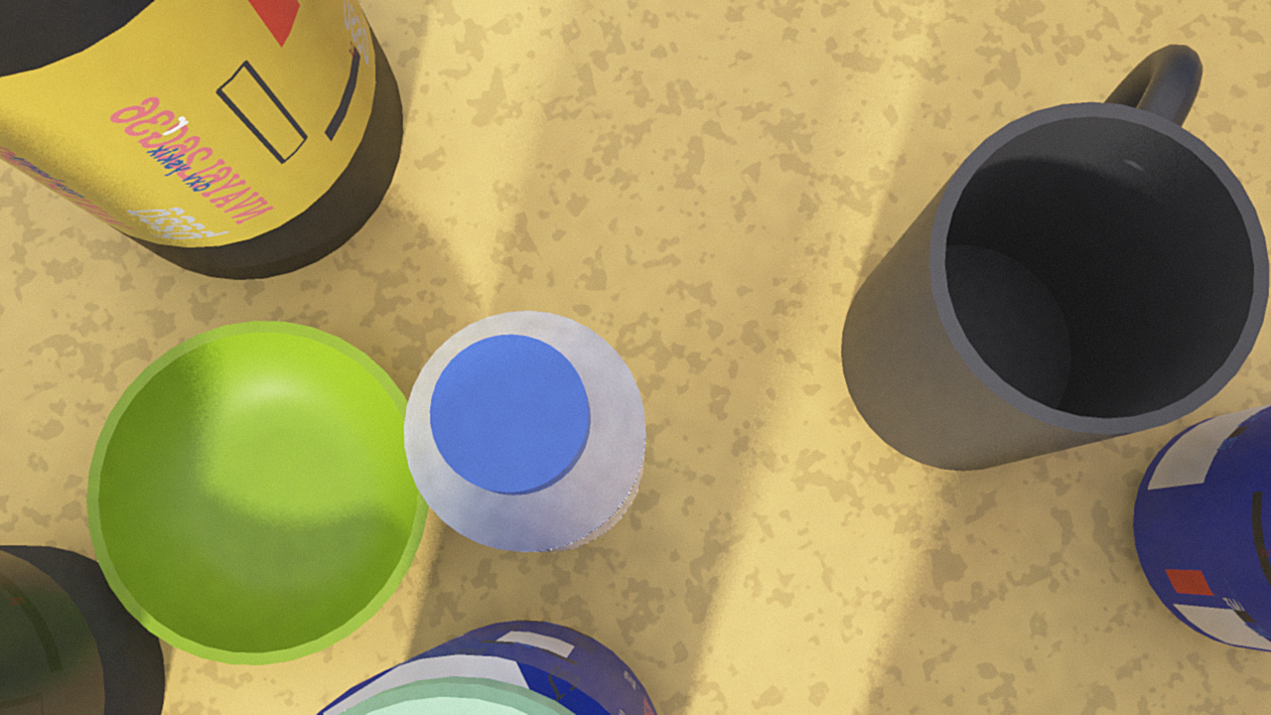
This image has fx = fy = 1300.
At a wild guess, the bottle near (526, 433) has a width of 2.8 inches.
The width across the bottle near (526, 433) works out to 2 inches.
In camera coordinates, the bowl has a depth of 13.8 inches.
